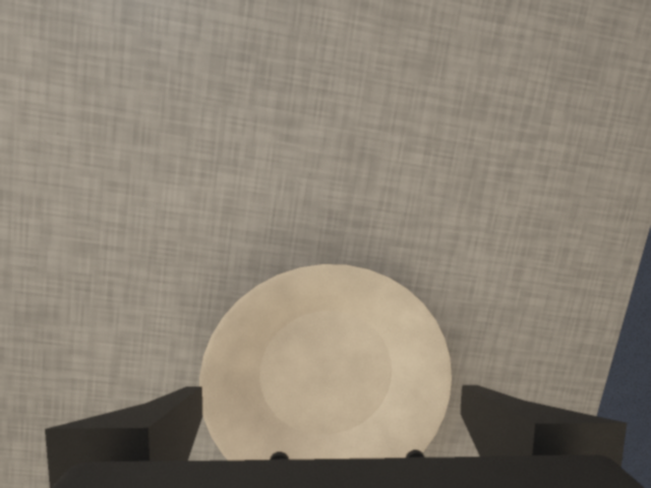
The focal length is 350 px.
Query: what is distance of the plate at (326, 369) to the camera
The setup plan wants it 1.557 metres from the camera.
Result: 0.243 metres
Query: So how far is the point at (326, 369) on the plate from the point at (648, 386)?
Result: 1.363 metres
